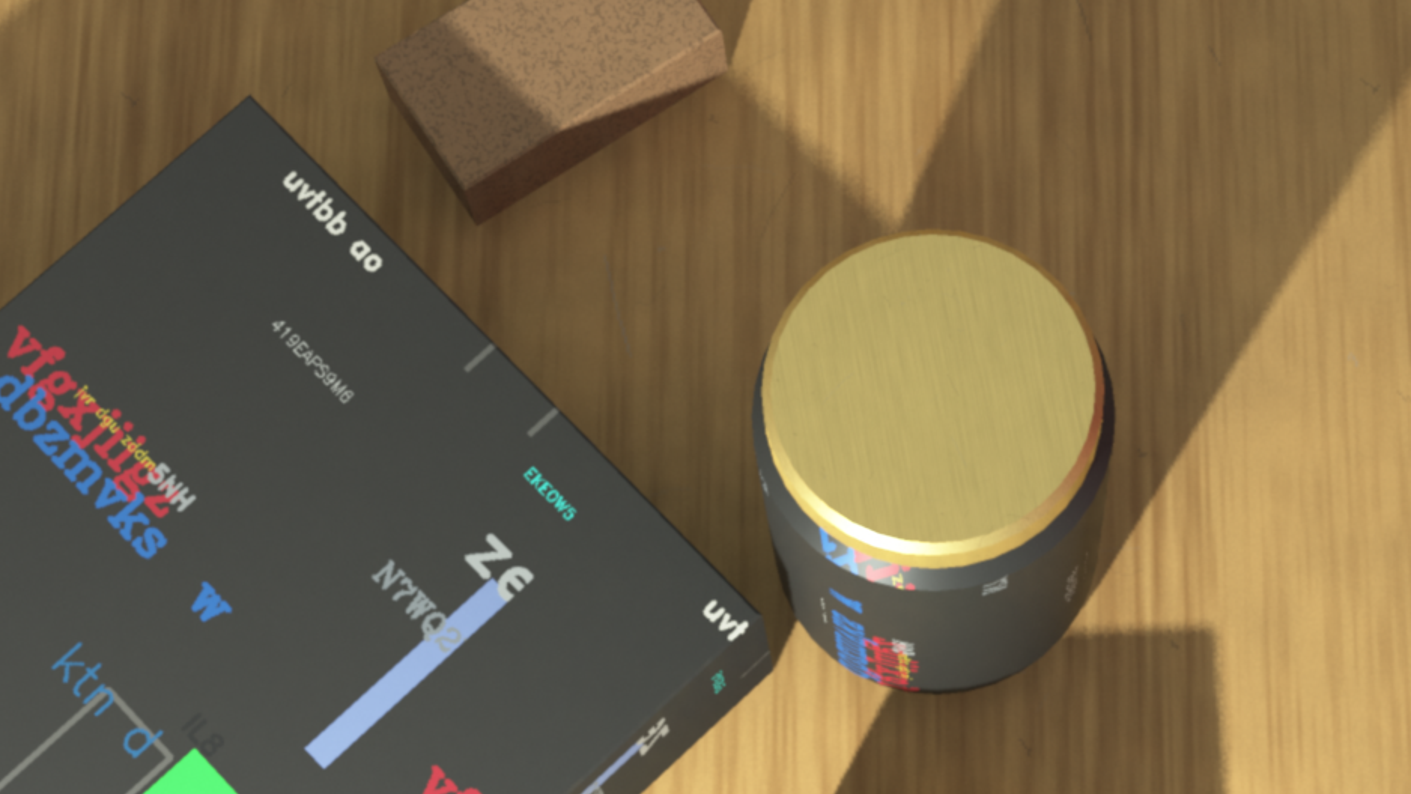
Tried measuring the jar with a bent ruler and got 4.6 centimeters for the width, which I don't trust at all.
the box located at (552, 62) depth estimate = 92.3 centimeters.
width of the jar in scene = 7.7 centimeters.
